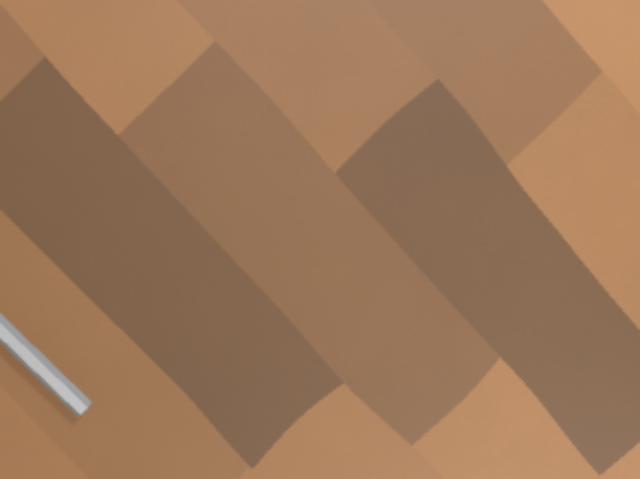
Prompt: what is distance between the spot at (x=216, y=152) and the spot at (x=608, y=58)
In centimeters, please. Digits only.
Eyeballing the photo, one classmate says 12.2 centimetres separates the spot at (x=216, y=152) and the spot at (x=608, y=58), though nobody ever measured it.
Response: 10.2

